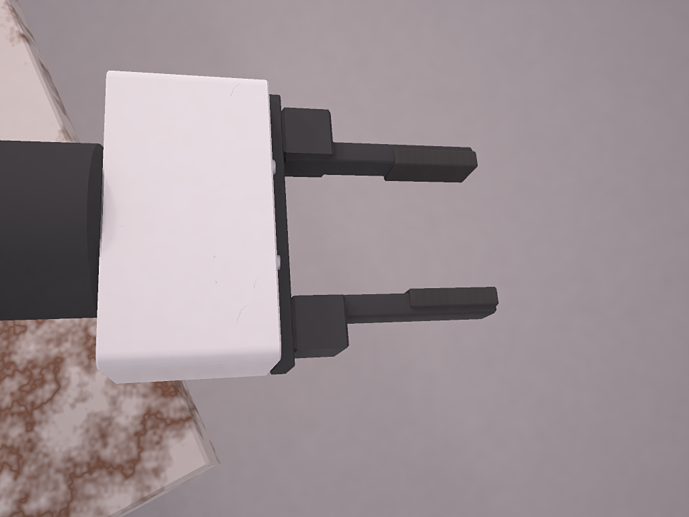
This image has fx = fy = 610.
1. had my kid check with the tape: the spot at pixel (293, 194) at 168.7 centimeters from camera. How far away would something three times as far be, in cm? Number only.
506.1
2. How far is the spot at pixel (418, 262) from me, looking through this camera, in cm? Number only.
162.9
